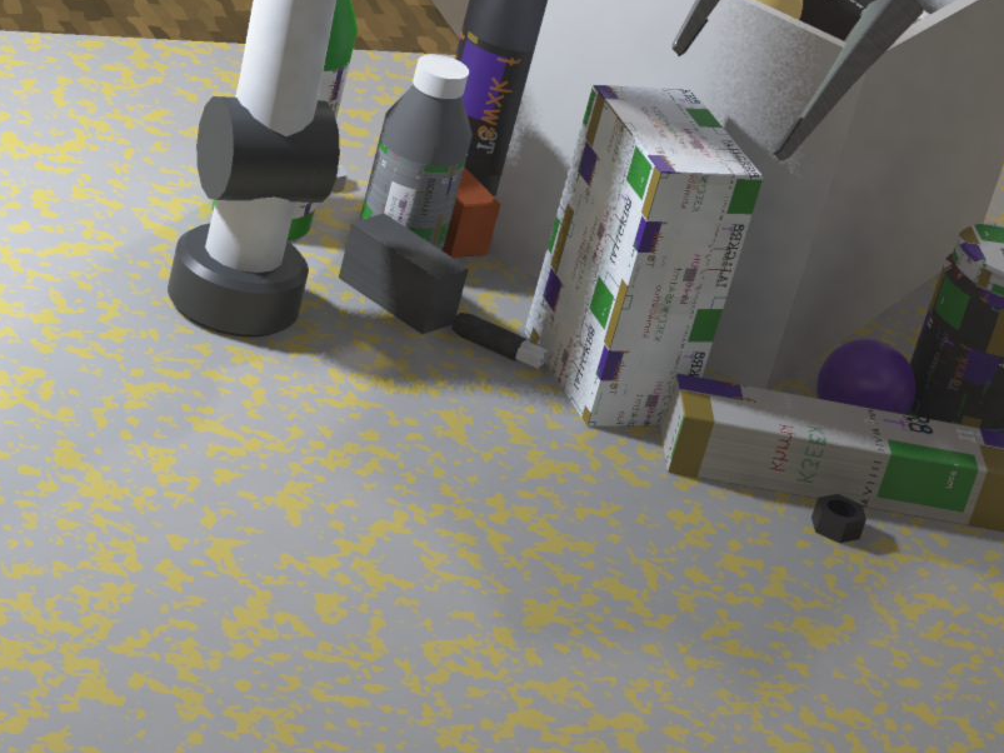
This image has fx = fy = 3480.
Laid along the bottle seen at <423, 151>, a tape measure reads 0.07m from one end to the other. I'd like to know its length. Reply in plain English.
0.07m end to end.
